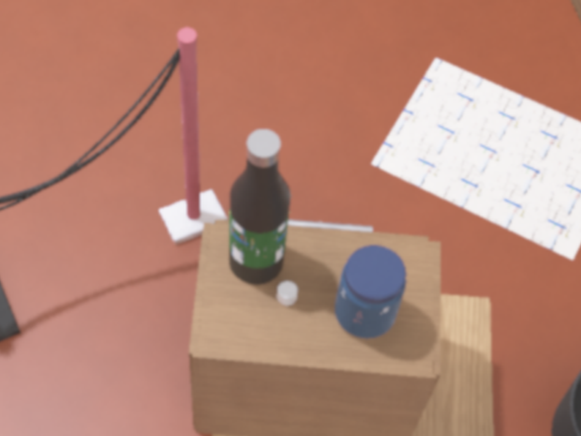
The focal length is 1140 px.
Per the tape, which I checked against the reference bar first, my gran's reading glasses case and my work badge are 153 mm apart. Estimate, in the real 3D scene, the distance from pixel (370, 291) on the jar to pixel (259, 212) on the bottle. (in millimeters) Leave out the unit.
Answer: 134
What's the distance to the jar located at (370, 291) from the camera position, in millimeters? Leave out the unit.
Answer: 1113
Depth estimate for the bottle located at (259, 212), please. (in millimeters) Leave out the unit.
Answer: 1091
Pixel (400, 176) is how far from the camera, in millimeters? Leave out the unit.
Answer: 1582
